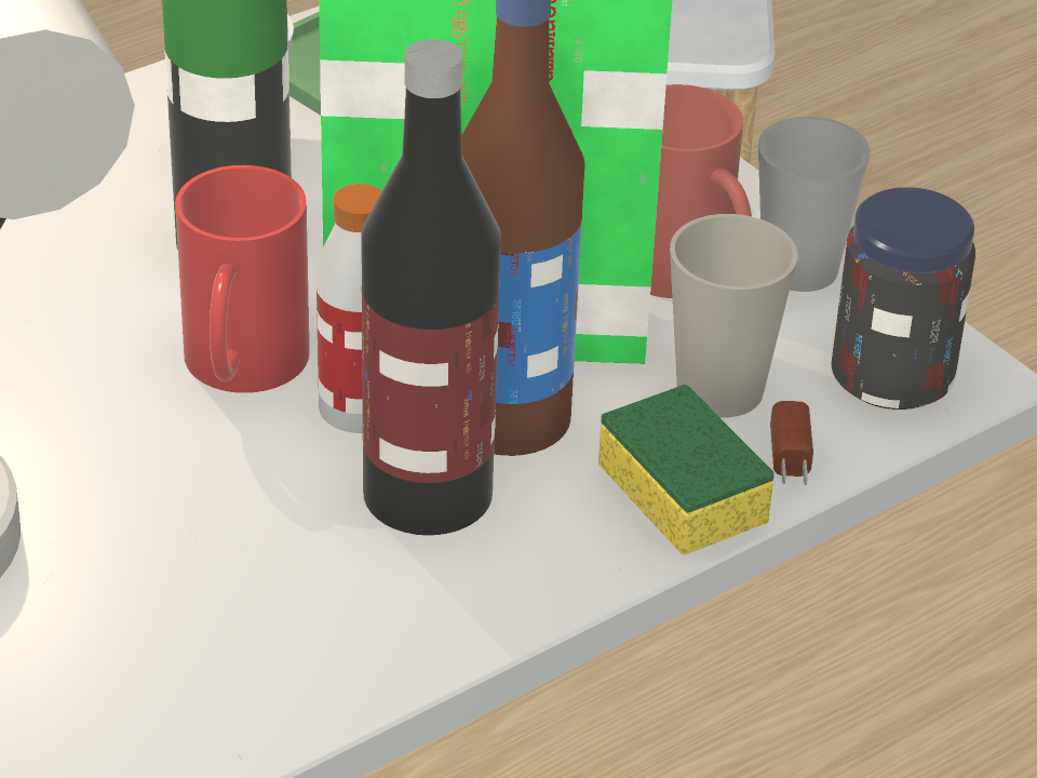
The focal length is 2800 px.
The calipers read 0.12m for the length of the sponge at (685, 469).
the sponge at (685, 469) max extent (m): 0.12
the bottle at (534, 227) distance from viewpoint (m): 1.83
